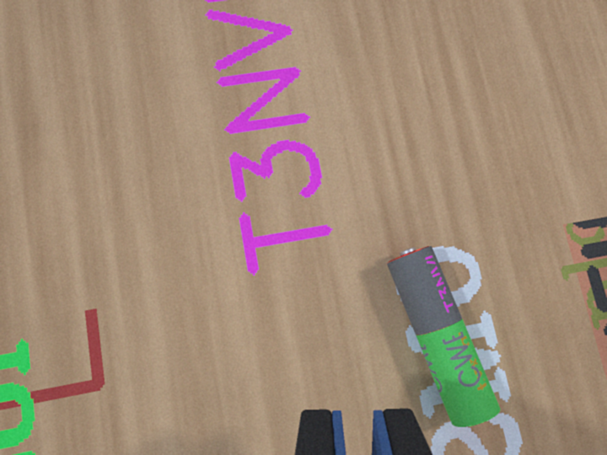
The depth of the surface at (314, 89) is 16.2 cm.
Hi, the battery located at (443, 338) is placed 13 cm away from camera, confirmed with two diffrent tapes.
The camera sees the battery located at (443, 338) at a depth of 13 cm.
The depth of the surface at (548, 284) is 14.8 cm.
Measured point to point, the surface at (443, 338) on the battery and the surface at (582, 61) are 10.7 cm apart.
